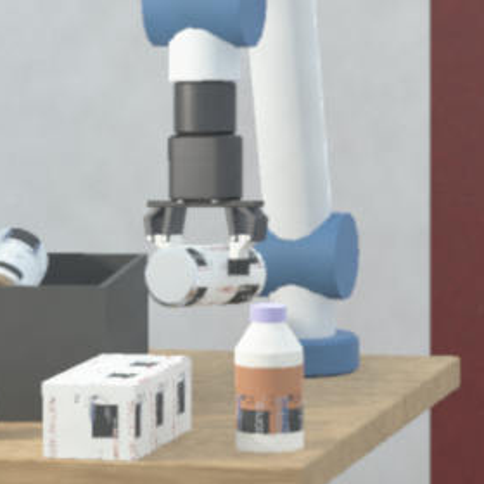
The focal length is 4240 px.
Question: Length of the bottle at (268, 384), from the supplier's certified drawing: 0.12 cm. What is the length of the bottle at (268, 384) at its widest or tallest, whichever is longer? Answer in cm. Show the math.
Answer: 0.12 cm can't be right, so I'll go by the picture.
Depth ≈ 353.8 cm
Edge pixels: (269, 305), (269, 452)
Size in pixels = 452 - 305 = 147 px
Real size = depth * size in pixels / focal length = 353.8 * 147 / 4240 = 12.3 cm
